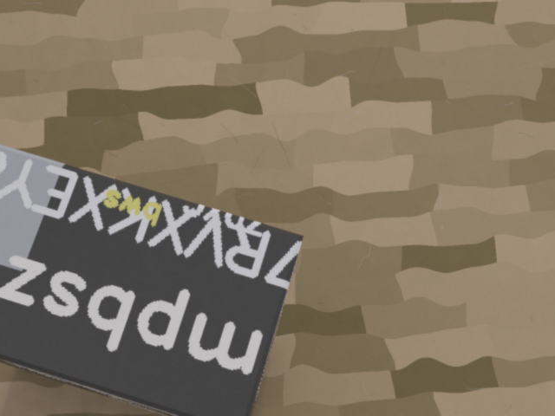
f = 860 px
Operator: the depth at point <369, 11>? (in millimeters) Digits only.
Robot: 361
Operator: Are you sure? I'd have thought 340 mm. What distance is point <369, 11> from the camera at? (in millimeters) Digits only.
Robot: 361
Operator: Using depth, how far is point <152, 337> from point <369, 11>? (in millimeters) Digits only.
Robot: 240
